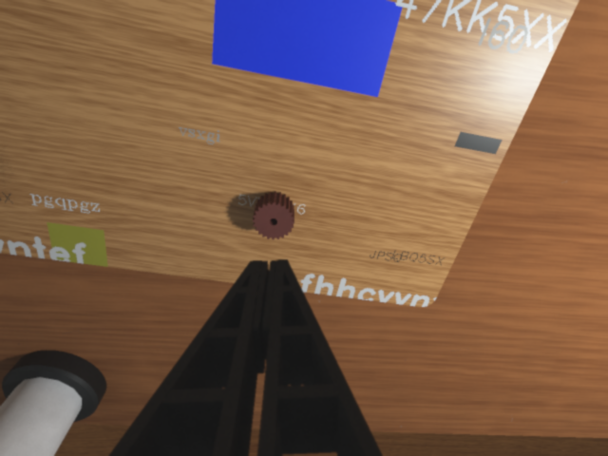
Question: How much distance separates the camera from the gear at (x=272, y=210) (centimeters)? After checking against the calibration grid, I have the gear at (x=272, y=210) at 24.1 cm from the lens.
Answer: Depth: 24.1 cm.

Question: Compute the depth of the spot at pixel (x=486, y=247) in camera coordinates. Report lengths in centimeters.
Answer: The depth is 28.9 cm.

